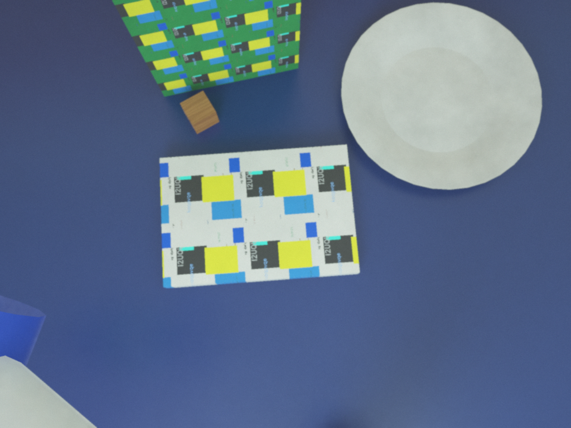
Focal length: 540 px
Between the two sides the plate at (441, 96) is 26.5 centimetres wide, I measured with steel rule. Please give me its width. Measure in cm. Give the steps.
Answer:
Real size = 26.5 cm (your figure)
No estimate is needed, so the answer is 26.5 cm.
